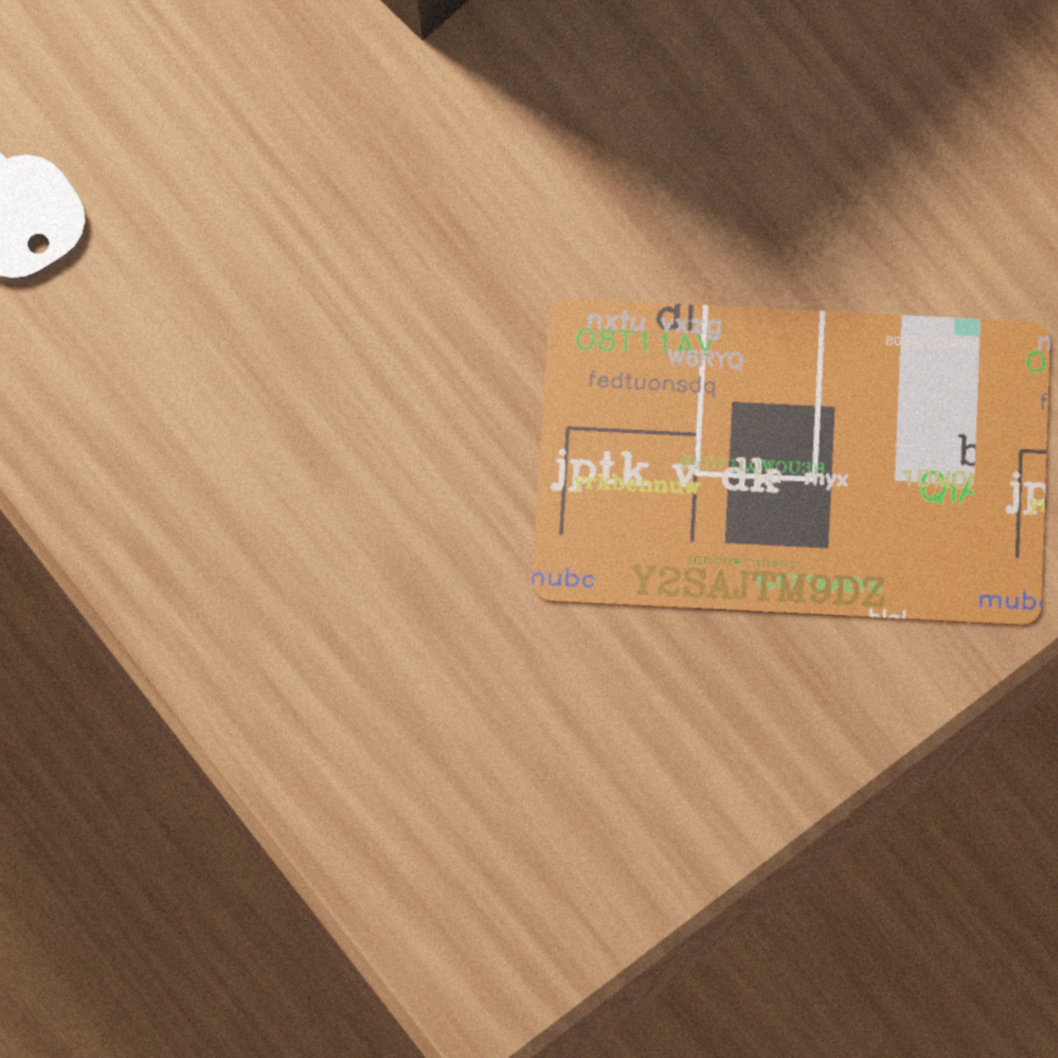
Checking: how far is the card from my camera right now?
87.3 centimetres
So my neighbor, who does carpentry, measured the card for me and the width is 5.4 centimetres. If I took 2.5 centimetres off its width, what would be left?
2.9 centimetres
